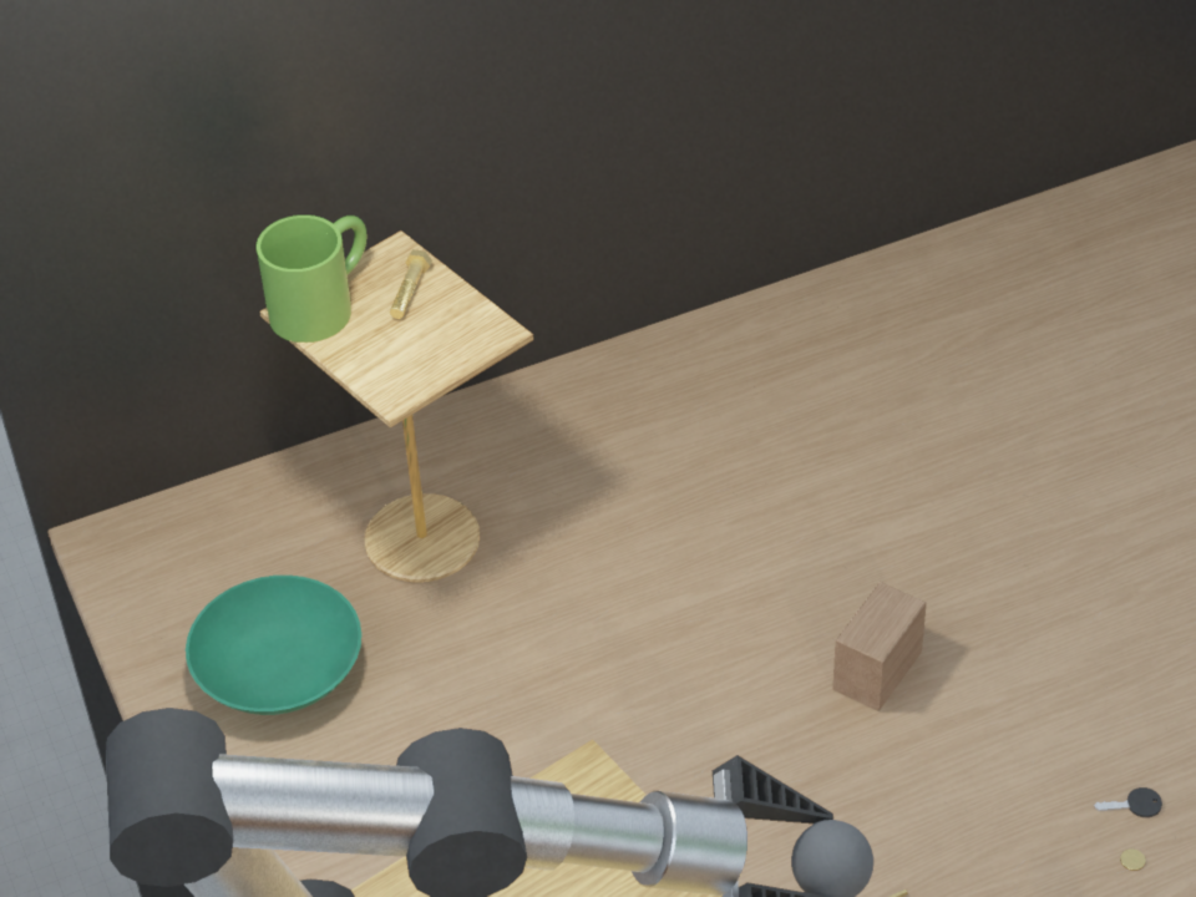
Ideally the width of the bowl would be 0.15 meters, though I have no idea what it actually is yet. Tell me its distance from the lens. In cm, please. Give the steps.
Physical size ≈ 14.7 cm
Edges: (186, 644), (360, 644)
Apparent size = 360 − 186 = 174 px
Focal length ≈ 2520 px
Distance = focal length × physical size / apparent size = 2520 × 14.7 / 174 = 212.9 cm
